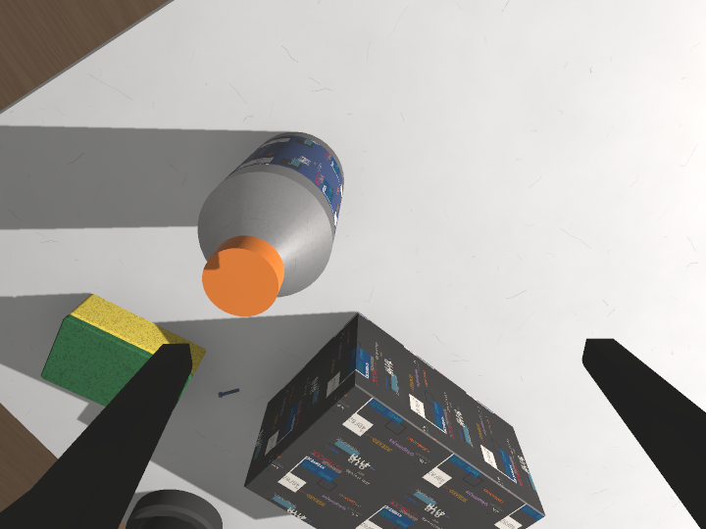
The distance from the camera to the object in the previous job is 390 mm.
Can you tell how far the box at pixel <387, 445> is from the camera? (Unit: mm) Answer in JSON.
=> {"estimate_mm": 308}
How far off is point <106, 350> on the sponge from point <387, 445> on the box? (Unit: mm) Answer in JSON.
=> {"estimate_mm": 212}
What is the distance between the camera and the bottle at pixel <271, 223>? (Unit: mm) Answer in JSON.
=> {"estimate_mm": 200}
